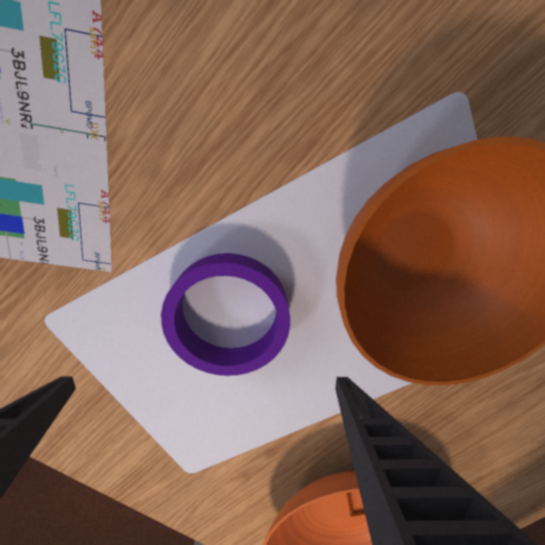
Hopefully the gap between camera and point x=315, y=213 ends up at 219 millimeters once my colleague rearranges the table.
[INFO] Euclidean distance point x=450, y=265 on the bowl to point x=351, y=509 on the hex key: 291 millimeters
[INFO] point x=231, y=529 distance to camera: 331 millimeters
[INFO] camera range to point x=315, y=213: 204 millimeters
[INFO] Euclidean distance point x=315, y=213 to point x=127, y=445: 288 millimeters
